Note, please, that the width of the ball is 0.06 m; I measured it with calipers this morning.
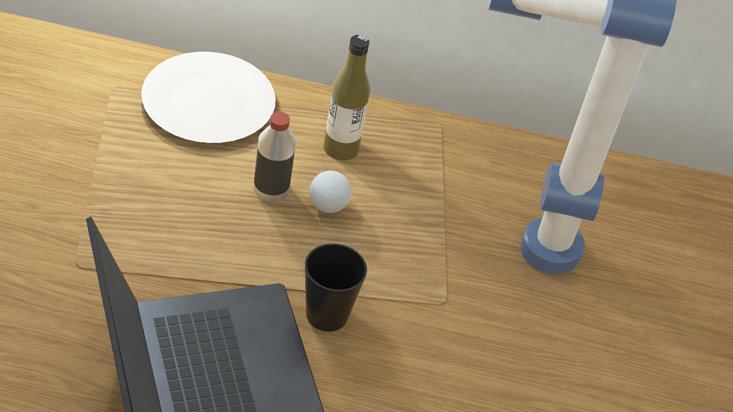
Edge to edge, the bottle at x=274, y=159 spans 0.05 m.
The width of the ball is 0.06 m.
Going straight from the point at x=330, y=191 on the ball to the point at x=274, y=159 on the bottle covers 0.09 m.
